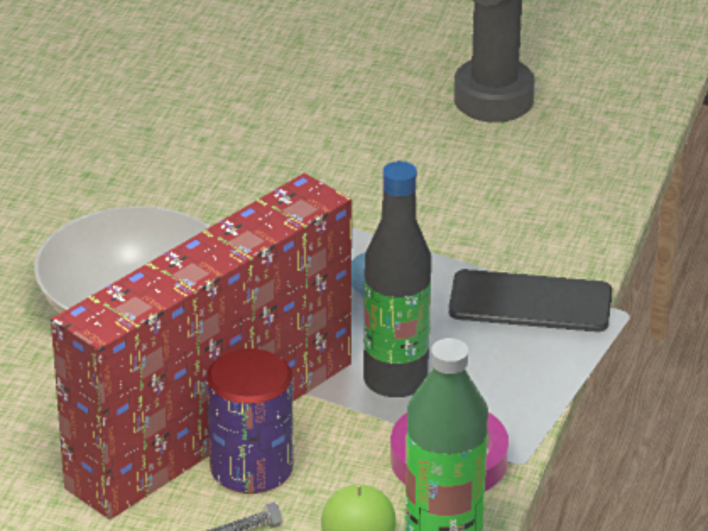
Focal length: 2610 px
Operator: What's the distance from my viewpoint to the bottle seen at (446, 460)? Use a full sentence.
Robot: The camera sees the bottle seen at (446, 460) at a depth of 2.15m.
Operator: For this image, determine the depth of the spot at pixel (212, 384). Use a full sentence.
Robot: Relative to the camera, the spot at pixel (212, 384) sits at a depth of 2.24m.
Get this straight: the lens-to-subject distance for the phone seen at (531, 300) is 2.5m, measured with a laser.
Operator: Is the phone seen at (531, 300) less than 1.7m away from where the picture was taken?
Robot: no
